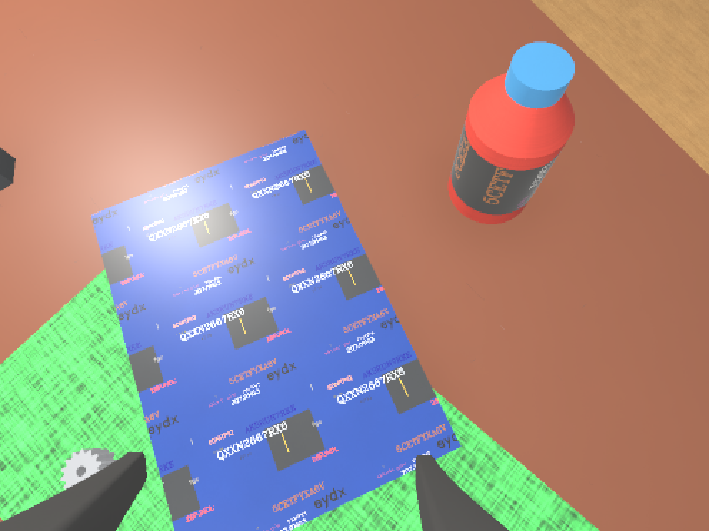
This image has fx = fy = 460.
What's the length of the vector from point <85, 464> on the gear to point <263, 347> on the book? 0.12 m.
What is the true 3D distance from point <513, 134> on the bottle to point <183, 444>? 0.253 m.
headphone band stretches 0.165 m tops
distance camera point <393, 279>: 0.312 m.
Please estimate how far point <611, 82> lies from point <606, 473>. 0.287 m.
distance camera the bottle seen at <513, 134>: 0.241 m.
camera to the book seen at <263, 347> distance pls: 0.282 m.
